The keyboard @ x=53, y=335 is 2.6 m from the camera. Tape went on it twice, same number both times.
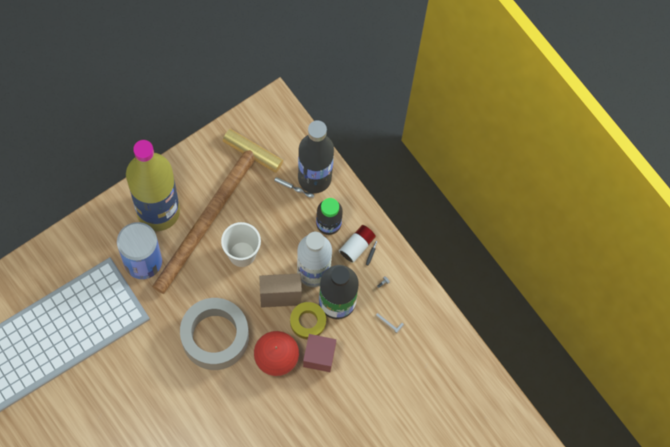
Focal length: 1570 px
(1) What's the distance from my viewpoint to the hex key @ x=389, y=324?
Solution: 2.6 m
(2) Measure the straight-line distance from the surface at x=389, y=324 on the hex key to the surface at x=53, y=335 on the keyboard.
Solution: 0.6 m
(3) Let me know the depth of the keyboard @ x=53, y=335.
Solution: 2.6 m
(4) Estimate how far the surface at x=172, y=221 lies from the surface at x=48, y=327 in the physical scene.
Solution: 0.3 m
